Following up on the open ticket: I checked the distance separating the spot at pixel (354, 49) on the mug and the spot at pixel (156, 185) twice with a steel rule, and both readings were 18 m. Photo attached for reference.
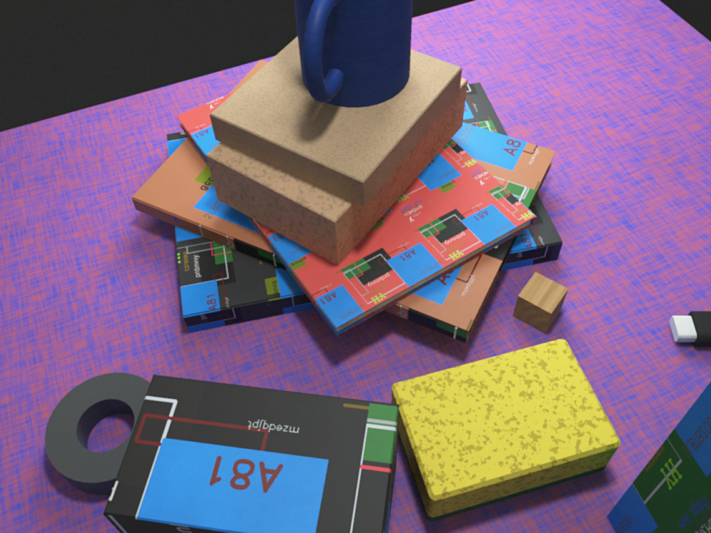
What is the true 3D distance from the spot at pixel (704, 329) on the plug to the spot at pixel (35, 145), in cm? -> 50.3 centimetres
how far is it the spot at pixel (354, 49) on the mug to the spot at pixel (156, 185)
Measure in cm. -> I think there's been a mix-up: it looks like 18 centimetres, not 18 m.
